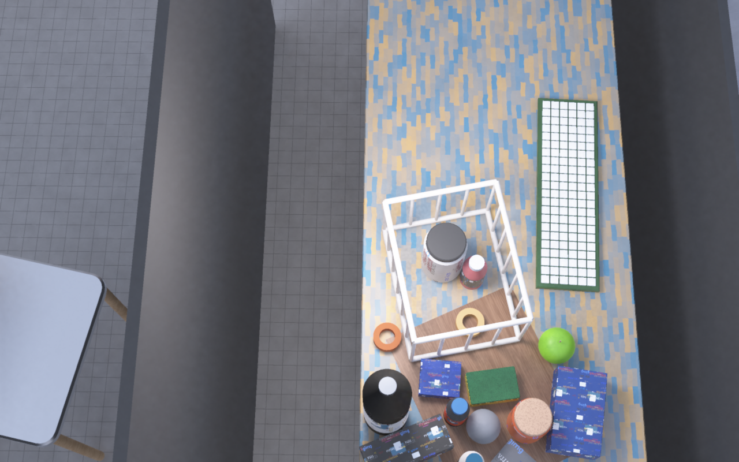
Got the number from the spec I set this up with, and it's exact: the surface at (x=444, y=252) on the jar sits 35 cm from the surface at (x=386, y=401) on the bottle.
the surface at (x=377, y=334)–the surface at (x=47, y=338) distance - 92 cm
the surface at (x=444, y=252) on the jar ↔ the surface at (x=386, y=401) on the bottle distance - 35 cm
